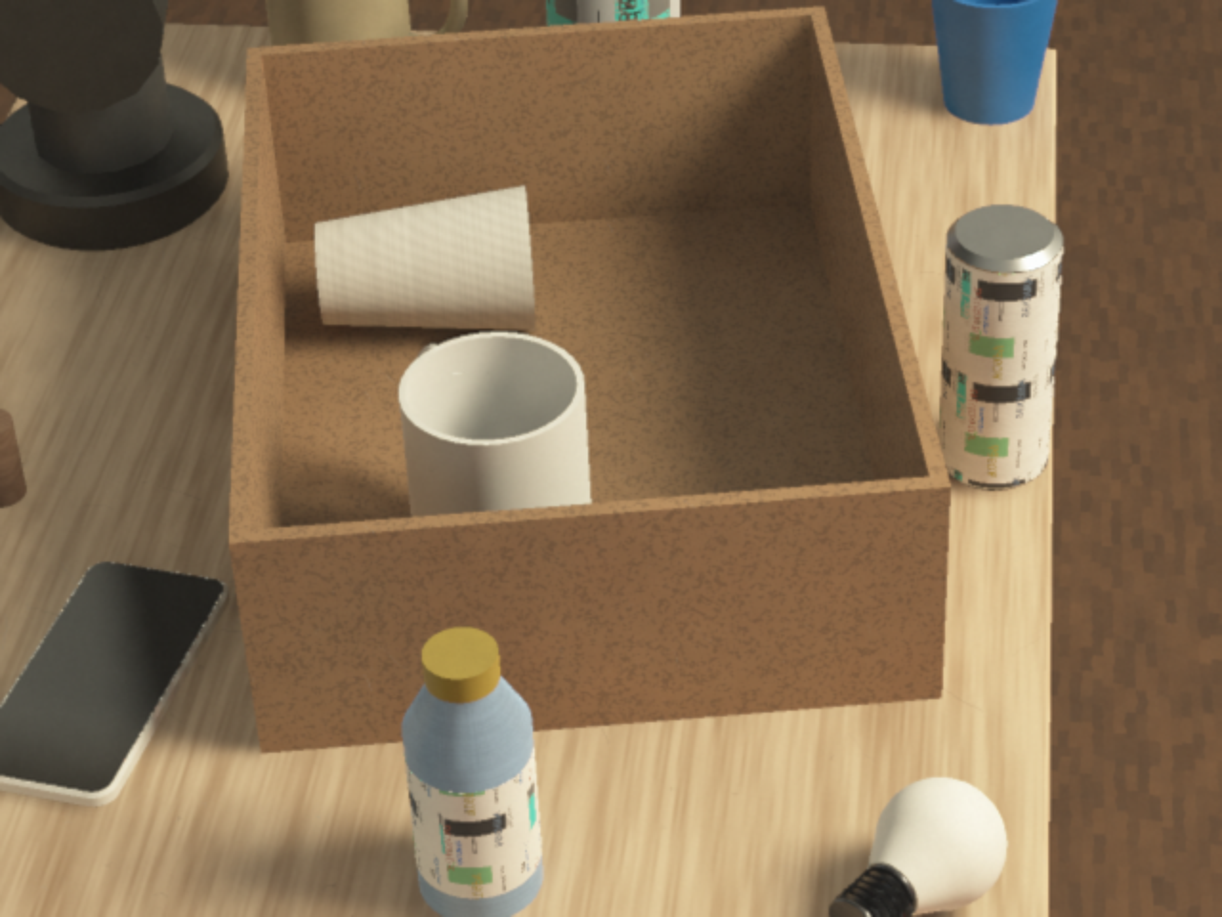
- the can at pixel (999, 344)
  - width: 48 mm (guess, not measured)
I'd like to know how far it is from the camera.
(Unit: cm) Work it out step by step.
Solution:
Actual size ~ 5.2 cm
Edge pixels: (941, 345), (1054, 349)
Size in pixels = sqrt((1054 - 941)**2 + (349 - 345)**2) = 113 px
Focal length ~ 2980 px
Depth = focal length * actual size / size in pixels = 2980 * 5.2 / 113 = 137.1 cm
